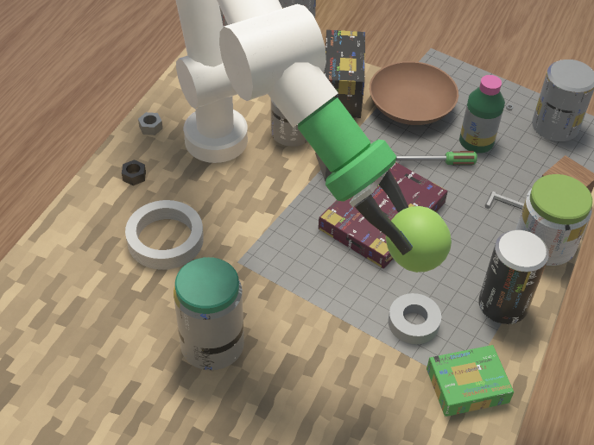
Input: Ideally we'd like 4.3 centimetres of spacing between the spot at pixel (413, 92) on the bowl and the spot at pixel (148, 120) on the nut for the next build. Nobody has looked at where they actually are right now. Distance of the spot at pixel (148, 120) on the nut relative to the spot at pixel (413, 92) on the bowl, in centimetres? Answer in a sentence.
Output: The Euclidean distance from the spot at pixel (413, 92) on the bowl to the spot at pixel (148, 120) on the nut measures 42.8 centimetres.
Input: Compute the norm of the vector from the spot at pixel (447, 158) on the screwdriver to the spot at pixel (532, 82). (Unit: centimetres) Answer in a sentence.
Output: As the crow flies, the spot at pixel (447, 158) on the screwdriver to the spot at pixel (532, 82) is 167.1 centimetres.
